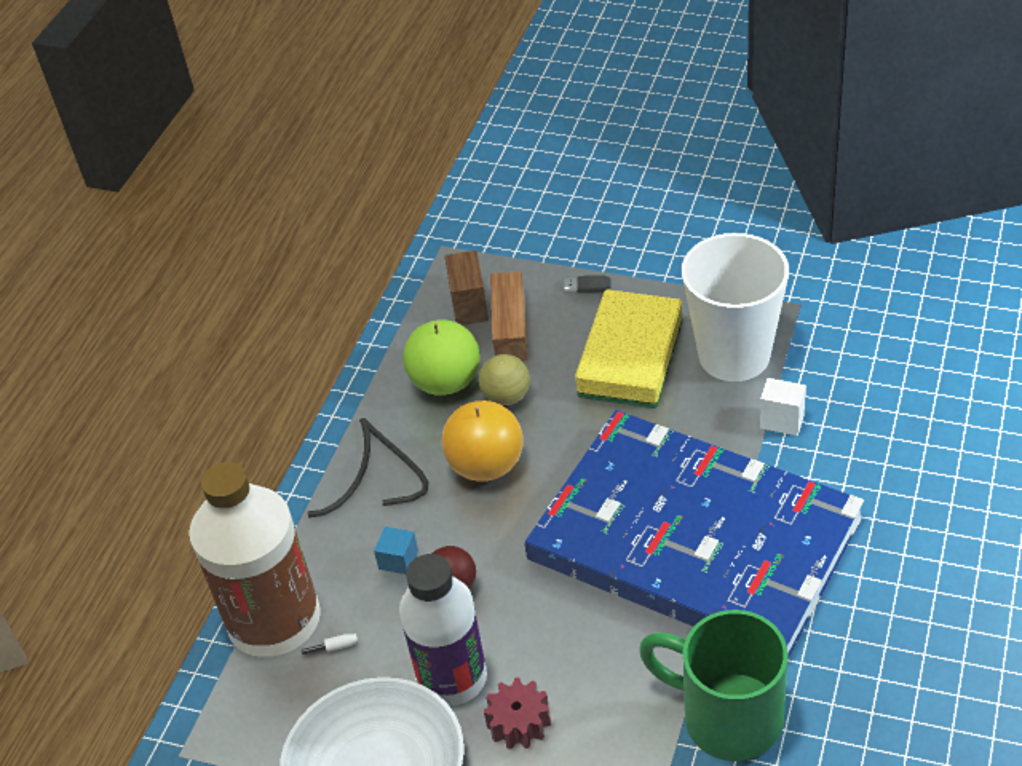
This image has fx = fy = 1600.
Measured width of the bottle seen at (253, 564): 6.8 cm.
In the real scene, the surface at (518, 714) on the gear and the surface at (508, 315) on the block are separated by 38.9 cm, point to point.
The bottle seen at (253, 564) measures 6.8 cm across.
